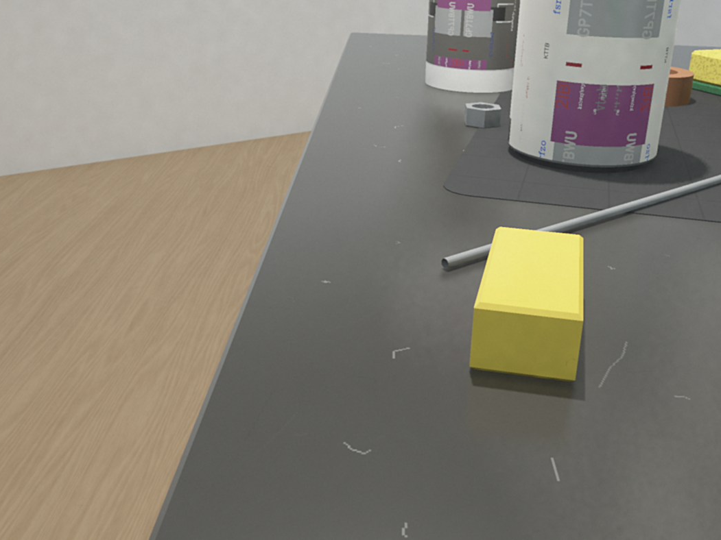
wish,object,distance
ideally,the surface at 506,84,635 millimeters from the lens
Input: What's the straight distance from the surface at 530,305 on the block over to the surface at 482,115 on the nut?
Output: Roughly 275 millimeters in a straight line.
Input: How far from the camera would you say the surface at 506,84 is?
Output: Depth: 570 millimeters.
